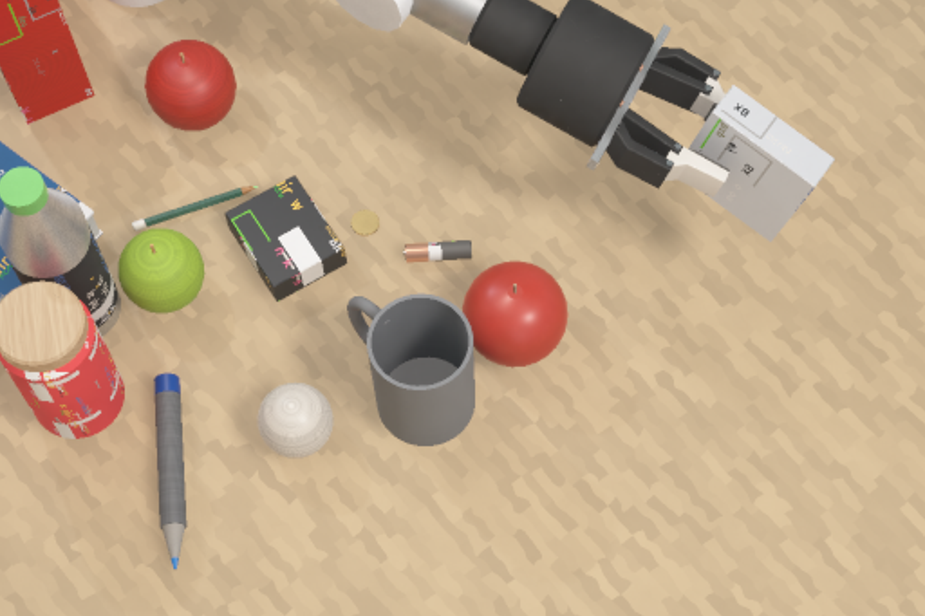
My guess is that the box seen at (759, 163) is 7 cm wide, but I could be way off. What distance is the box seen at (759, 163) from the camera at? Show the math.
Physical size ~ 8.2 cm
Edge pixels: (703, 127), (803, 201)
Size in pixels = sqrt((803 - 703)**2 + (201 - 127)**2) = 124 px
Focal length ~ 1780 px
Depth = focal length * physical size / size in pixels = 1780 * 8.2 / 124 = 117.7 cm
